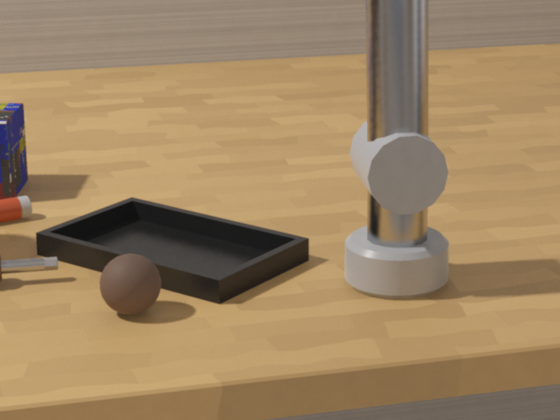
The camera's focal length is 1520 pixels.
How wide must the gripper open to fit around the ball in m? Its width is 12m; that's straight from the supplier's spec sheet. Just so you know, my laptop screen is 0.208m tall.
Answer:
I think there's been a mix-up: it looks like 0.042m, not 12m.
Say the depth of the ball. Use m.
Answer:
About 1.049m.
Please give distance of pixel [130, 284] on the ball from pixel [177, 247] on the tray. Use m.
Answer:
About 0.151m.
